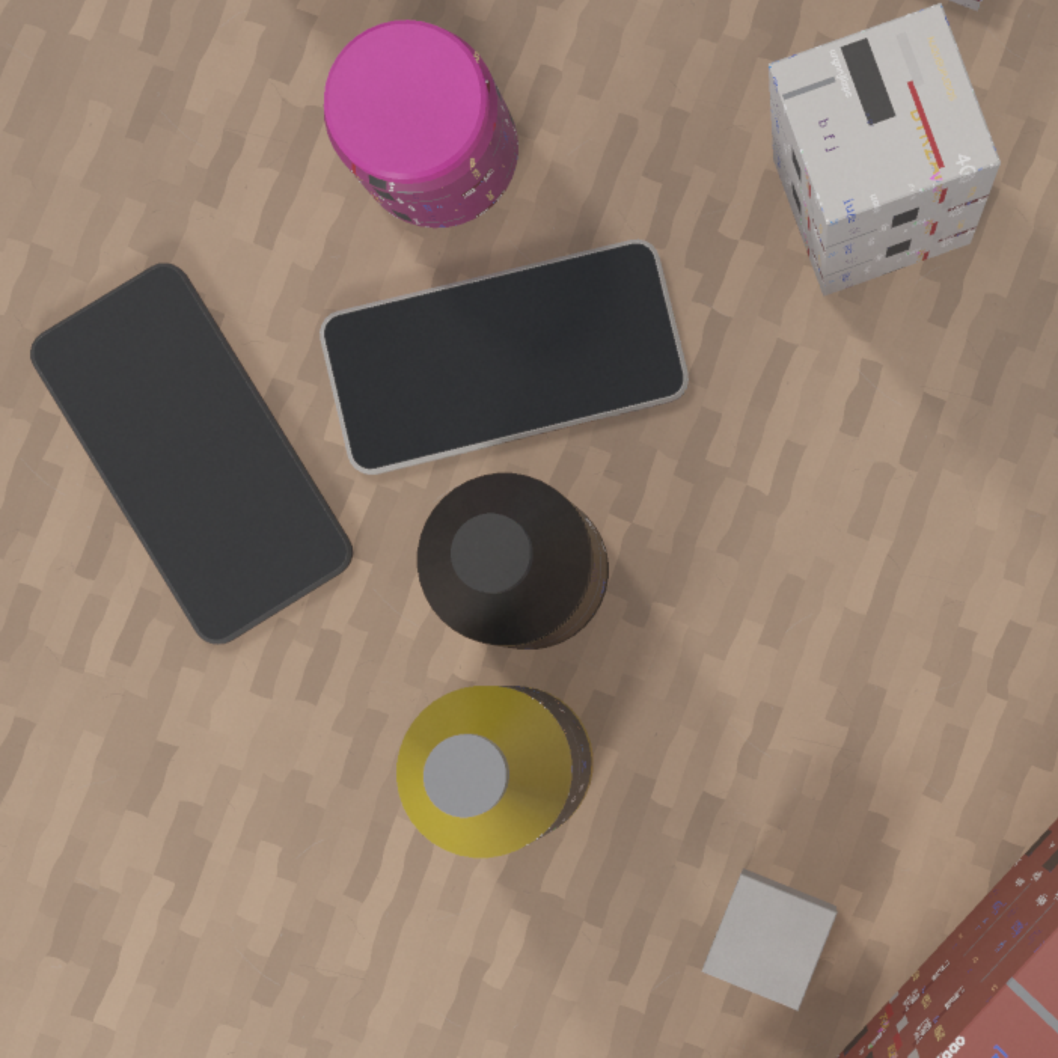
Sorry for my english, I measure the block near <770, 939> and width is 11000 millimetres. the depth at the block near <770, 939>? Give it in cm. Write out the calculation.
11000 millimetres can't be right, so I'll go by the picture.
Physical size: about 4.3 cm
Edges: (722, 920), (817, 958)
Apparent size = sqrt((817 - 722)^2 + (958 - 920)^2) = 102 px
Focal length: about 3090 px
Distance = focal length * physical size / apparent size = 3090 * 4.3 / 102 = 130.3 cm
